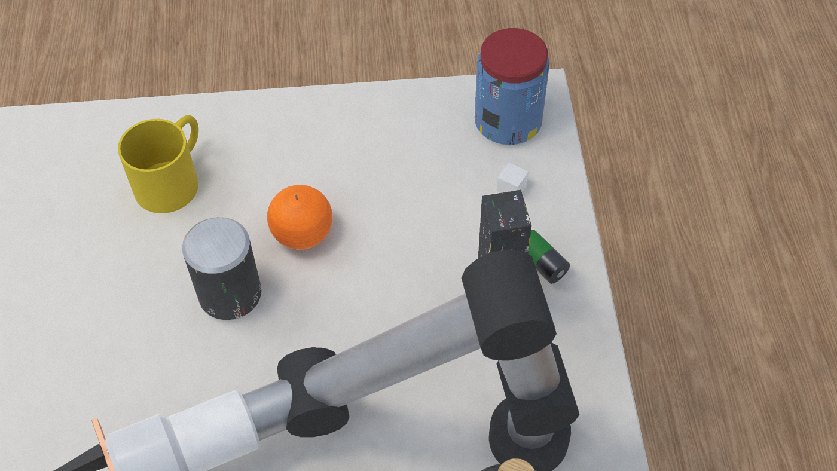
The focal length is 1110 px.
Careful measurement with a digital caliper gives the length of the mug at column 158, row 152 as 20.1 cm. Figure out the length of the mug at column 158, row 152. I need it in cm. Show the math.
Physical size ≈ 20.1 cm, as given
There's nothing to calculate: the length is 20.1 cm.
